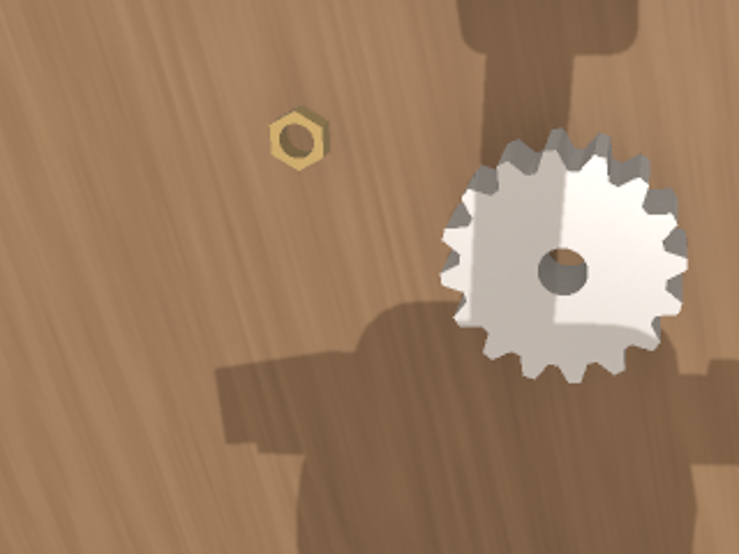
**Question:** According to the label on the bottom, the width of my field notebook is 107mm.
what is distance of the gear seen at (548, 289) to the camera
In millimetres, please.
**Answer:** 216

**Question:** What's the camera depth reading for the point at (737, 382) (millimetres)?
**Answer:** 229

